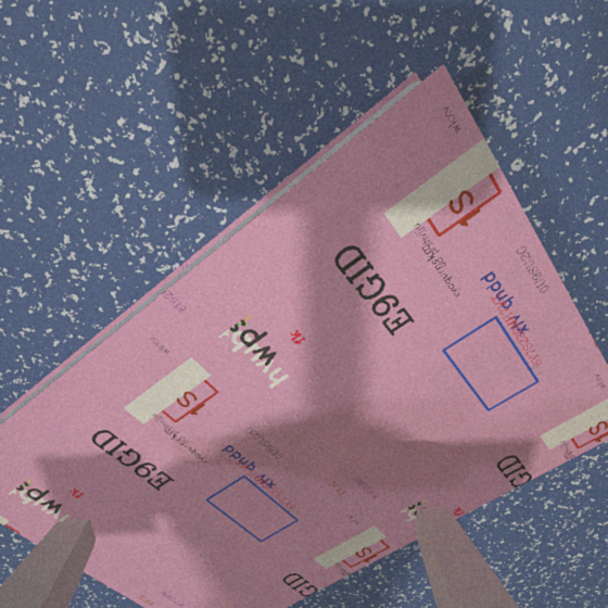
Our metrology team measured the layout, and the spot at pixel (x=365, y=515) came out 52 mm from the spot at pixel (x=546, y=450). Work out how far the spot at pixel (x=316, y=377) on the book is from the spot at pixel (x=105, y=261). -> 58 mm.
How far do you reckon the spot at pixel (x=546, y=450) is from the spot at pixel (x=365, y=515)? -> 52 mm.
